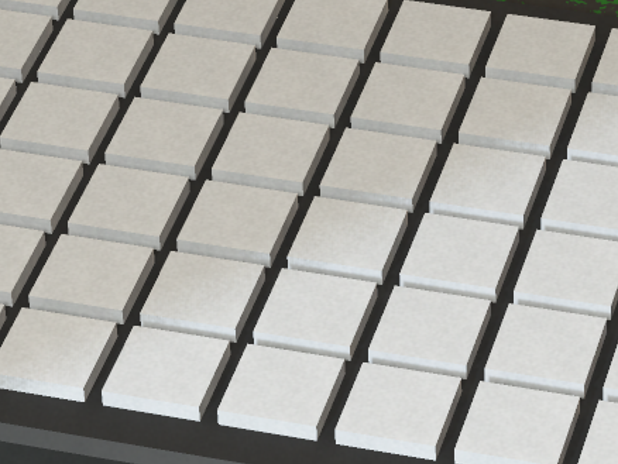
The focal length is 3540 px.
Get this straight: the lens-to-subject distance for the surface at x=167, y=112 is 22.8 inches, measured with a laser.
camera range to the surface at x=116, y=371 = 20.9 inches
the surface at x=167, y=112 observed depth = 22.8 inches
